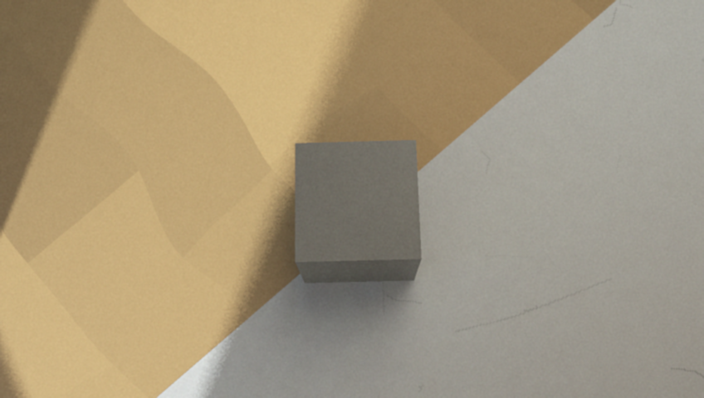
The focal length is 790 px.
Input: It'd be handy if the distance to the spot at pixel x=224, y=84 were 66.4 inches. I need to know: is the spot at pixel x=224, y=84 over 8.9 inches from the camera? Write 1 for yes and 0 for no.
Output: 1
